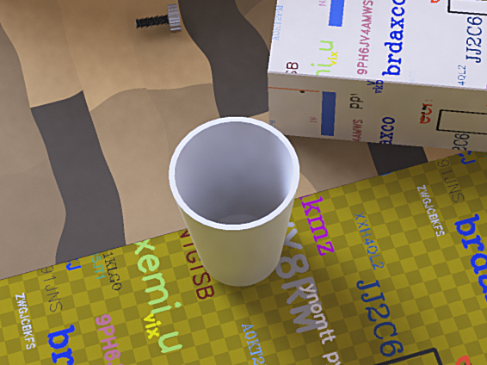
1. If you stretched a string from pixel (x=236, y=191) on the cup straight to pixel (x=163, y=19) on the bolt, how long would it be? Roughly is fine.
About 15 centimetres
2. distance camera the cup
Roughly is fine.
About 77 centimetres
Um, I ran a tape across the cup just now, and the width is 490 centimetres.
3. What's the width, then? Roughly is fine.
About 7 centimetres, going by the photo. Is 490 centimetres a typo?
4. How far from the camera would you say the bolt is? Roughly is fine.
About 85 centimetres
